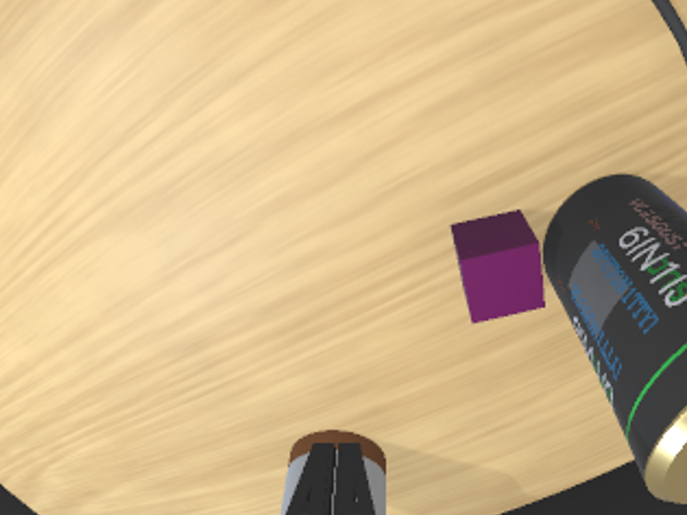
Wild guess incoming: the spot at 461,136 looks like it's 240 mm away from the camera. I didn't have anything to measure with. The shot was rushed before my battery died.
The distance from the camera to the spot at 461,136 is 185 mm.
